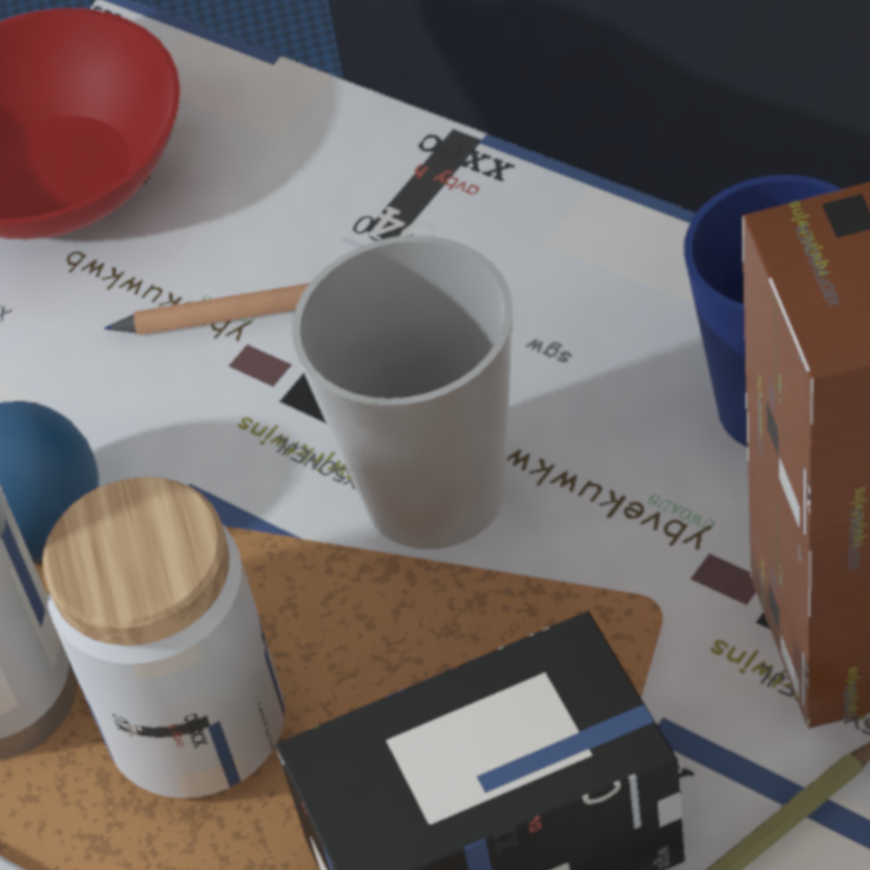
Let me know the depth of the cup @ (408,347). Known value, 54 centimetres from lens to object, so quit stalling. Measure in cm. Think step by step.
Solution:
Distance ~ 54.0 cm (as stated)
So the depth is 54.0 cm.
